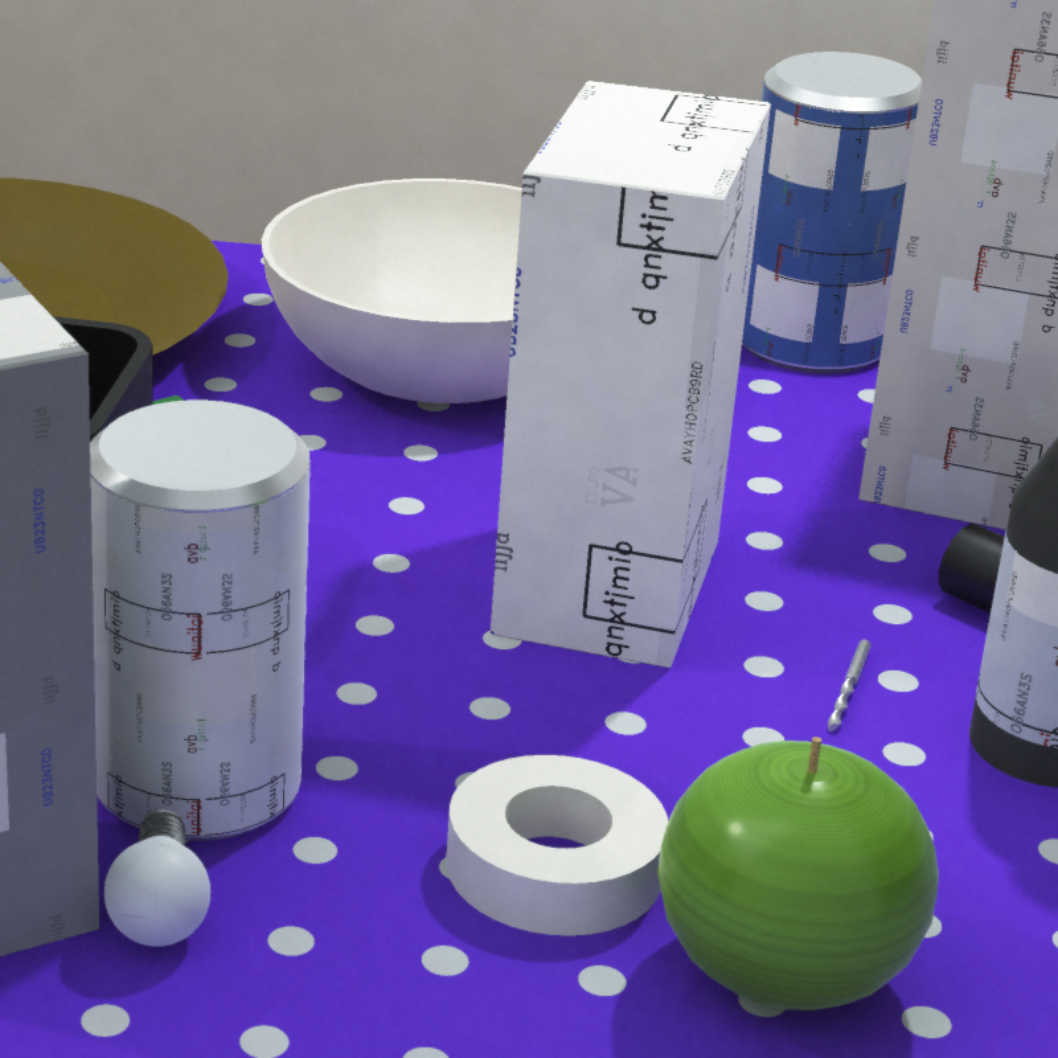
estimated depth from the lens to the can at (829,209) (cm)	102
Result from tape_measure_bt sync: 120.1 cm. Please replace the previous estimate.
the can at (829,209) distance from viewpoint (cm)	120.1
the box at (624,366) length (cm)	22.7
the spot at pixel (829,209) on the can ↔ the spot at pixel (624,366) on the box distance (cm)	30
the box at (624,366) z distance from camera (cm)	95.1
